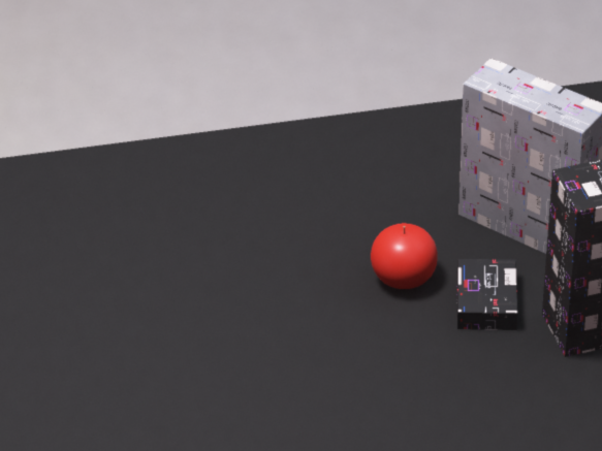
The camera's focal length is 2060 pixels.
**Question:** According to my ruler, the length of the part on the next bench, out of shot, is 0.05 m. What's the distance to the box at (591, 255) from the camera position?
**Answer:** 2.1 m.

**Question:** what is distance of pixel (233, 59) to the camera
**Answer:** 4.03 m.

